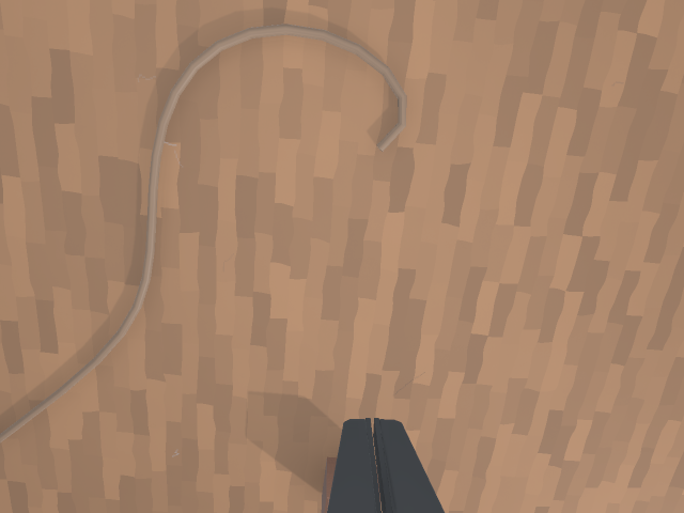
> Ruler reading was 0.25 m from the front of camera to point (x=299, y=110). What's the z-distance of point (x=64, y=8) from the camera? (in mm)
~230 mm
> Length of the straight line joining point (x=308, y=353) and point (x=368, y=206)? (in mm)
~122 mm
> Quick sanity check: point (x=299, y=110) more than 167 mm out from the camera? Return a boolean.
True
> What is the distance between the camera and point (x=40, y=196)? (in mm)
~260 mm
